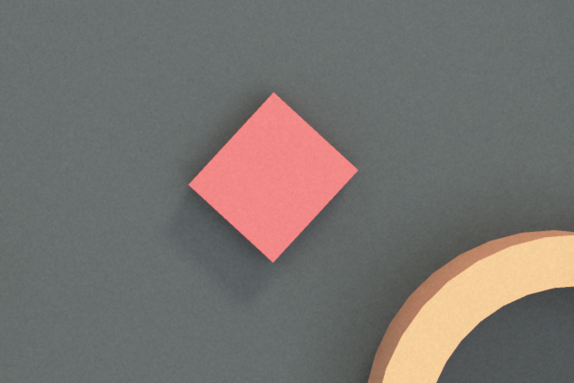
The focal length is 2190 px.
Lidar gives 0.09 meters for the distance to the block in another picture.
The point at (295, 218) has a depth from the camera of 0.572 meters.
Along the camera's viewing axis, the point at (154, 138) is 0.587 meters out.
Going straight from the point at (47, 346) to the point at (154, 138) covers 0.062 meters.
